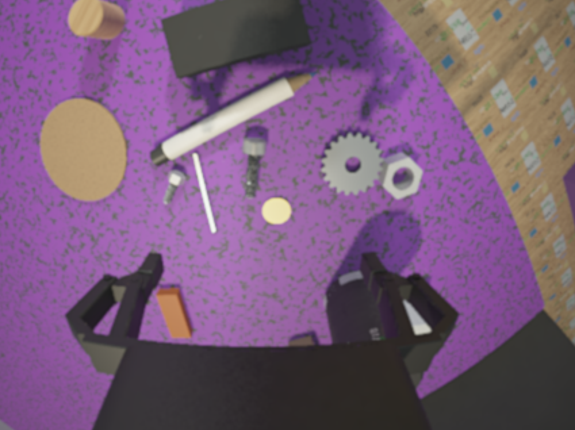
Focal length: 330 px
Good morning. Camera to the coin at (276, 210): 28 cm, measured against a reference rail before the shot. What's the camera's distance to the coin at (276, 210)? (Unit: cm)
28 centimeters
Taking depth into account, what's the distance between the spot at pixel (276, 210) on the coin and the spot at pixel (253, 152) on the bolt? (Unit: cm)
6 centimeters
